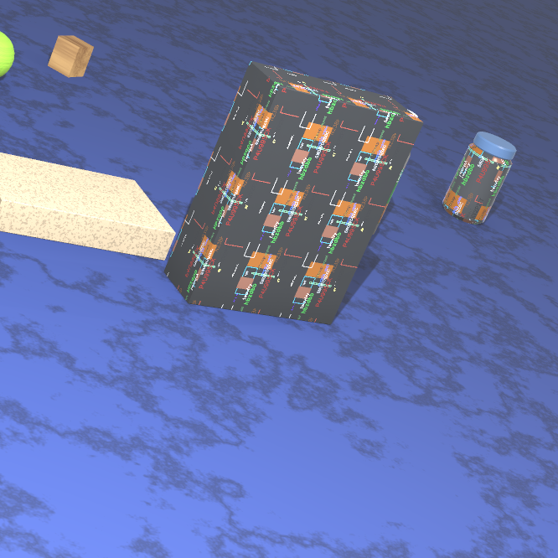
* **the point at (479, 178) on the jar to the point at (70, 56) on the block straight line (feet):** 1.8
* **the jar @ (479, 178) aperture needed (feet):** 0.2
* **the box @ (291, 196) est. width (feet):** 0.6
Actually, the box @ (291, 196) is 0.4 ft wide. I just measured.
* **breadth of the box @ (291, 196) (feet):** 0.4
